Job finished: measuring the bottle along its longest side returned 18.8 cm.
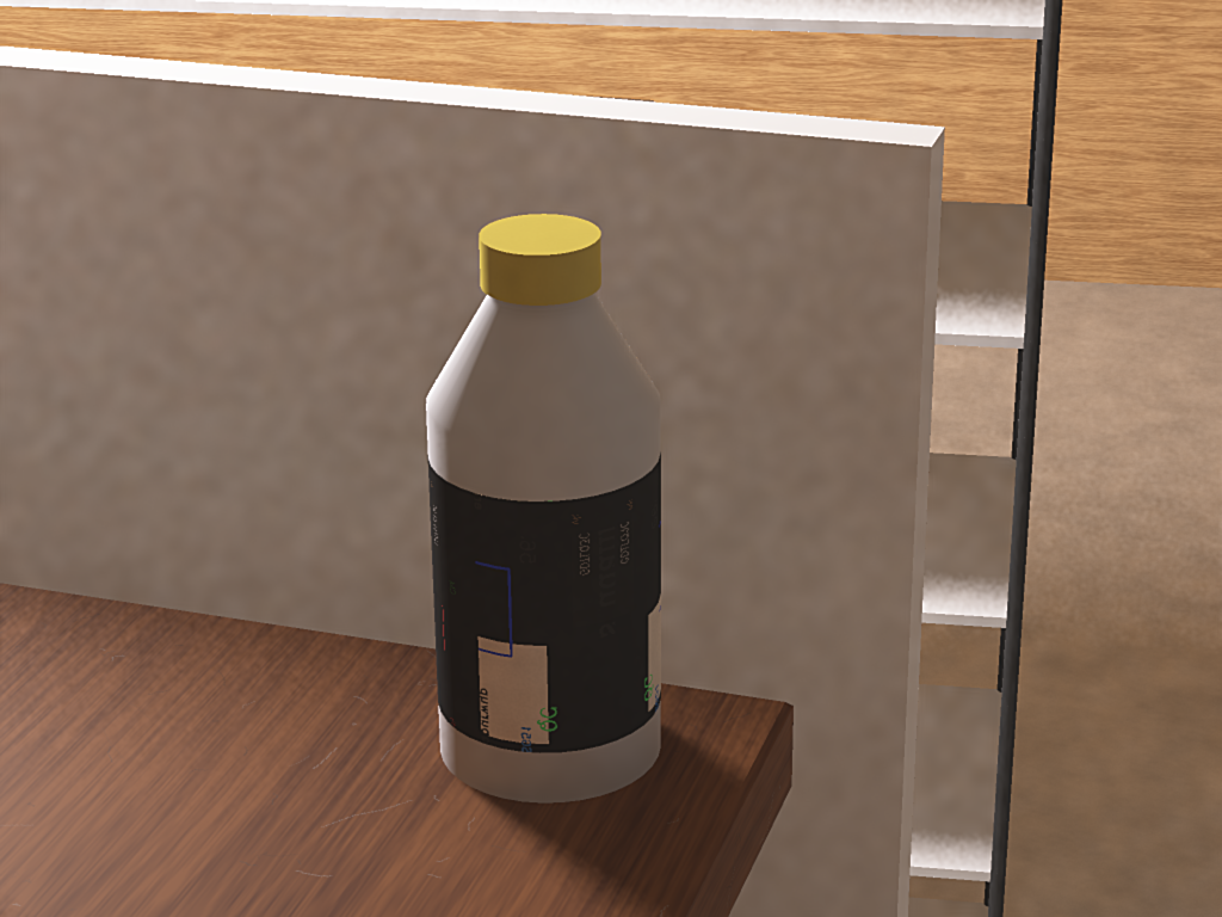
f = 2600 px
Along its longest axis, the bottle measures 18.8 cm.
